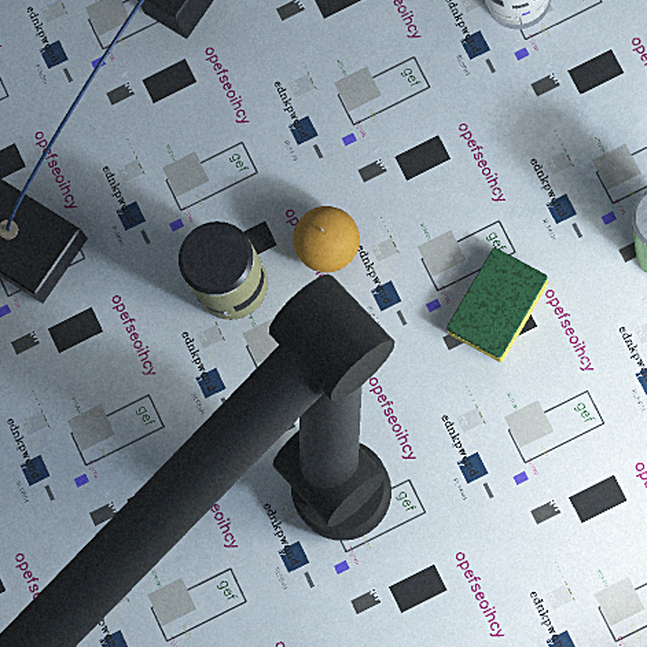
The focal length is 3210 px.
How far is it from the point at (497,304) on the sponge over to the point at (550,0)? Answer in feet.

1.1 feet.

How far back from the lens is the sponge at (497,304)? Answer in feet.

10.4 feet.

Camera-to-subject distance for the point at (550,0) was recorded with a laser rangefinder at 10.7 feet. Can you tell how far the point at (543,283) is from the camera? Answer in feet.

10.4 feet.

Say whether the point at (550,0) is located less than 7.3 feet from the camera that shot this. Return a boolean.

False

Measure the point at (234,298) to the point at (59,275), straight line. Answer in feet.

0.7 feet.

